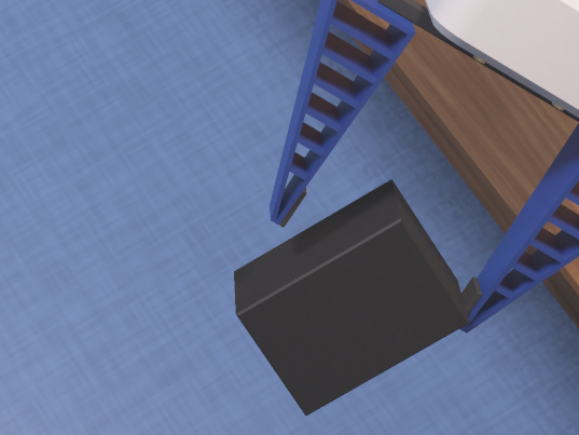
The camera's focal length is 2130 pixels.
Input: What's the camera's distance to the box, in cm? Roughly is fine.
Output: Approx. 79 centimetres.
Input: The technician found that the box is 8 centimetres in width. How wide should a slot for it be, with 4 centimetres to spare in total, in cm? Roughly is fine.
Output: 12 centimetres.
